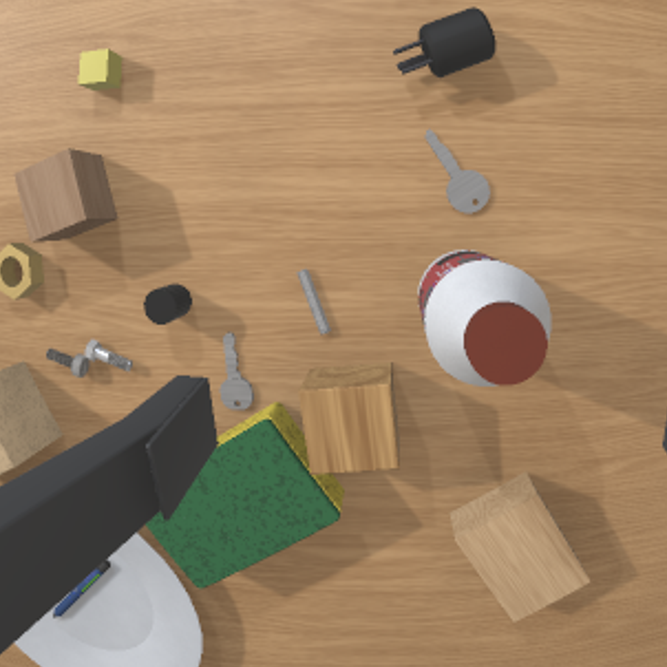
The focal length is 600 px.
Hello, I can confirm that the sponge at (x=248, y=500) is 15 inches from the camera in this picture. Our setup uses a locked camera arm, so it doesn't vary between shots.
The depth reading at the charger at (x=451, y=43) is 12 inches.
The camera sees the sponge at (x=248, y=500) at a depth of 15 inches.
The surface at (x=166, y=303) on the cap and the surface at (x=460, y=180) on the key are 8 inches apart.
